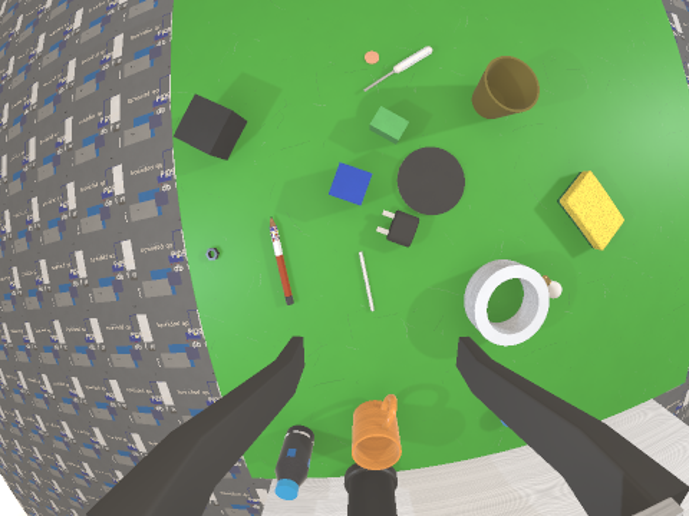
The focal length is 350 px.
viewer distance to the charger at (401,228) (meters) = 0.419
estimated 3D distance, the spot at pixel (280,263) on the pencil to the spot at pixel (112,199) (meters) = 1.446
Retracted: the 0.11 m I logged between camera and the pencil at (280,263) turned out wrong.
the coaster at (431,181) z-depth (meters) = 0.426
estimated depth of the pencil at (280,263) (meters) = 0.446
